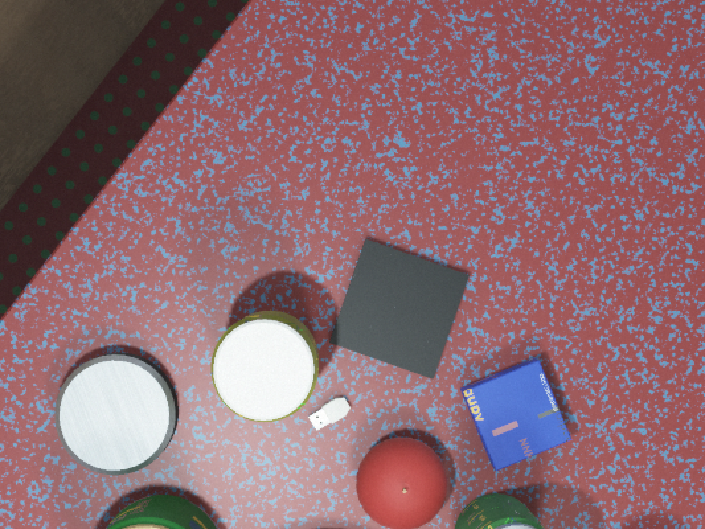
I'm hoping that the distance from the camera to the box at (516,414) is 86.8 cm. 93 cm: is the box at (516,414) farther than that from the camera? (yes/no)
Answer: yes
